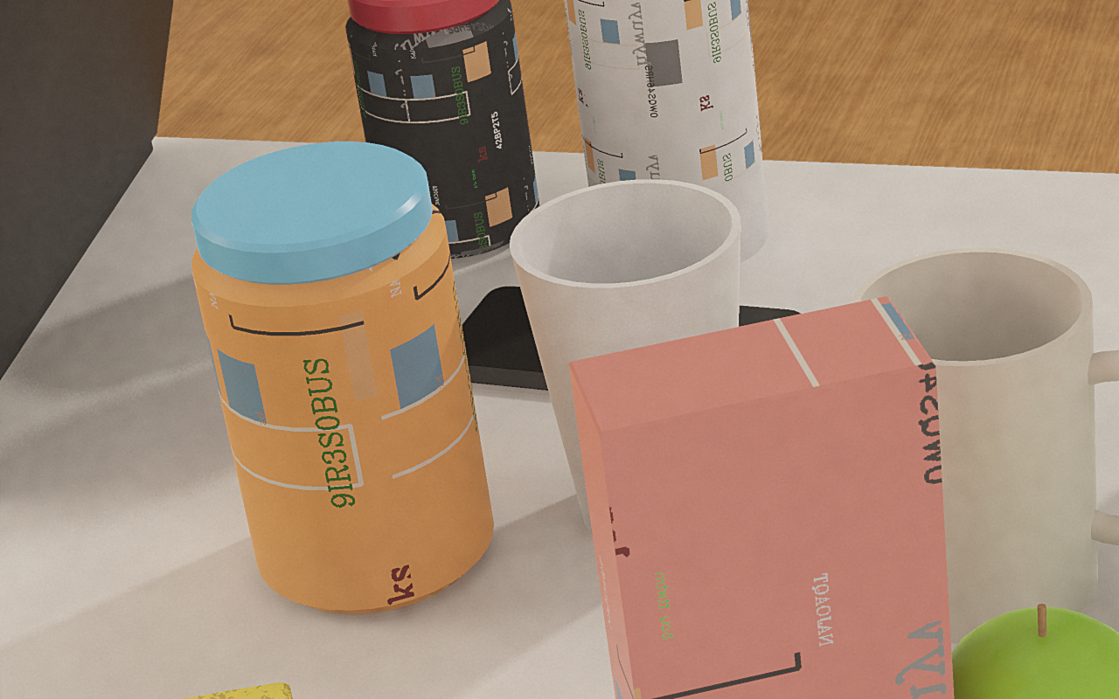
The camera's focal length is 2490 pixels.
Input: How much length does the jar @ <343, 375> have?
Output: 16.3 centimeters
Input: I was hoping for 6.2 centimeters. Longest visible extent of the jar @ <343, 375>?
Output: 16.3 centimeters
